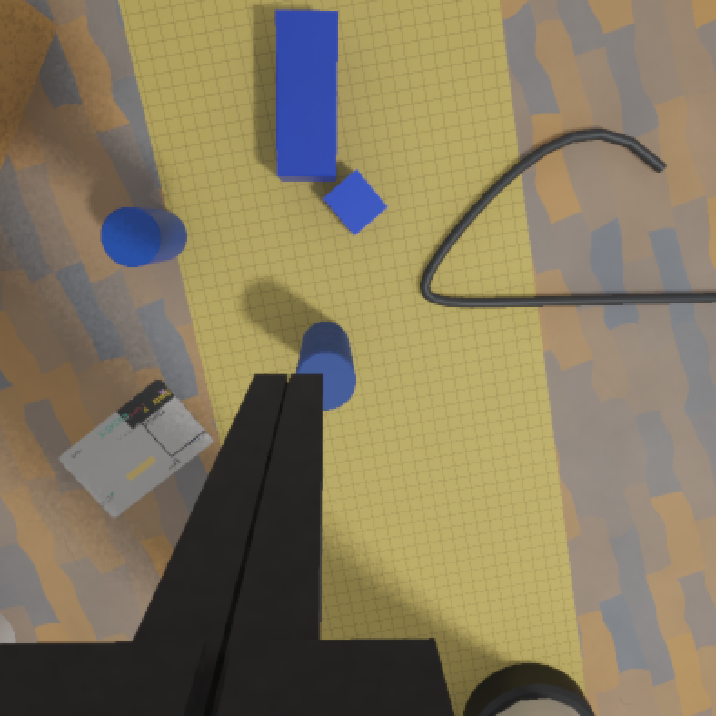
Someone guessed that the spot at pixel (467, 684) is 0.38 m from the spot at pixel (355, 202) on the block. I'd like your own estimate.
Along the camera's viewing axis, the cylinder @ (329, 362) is 0.25 m out.
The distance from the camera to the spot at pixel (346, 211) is 0.29 m.
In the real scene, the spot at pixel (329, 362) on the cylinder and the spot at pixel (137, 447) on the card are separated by 0.17 m, point to point.
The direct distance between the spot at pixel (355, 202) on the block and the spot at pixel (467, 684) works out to 0.34 m.
